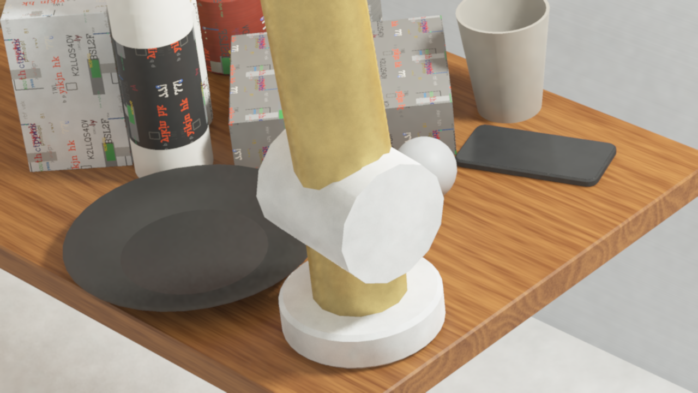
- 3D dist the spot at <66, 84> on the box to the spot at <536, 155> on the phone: 0.45 m.
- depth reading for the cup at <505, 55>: 2.37 m.
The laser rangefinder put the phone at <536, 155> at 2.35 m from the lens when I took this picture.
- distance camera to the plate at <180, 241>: 2.3 m.
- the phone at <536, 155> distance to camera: 2.35 m.
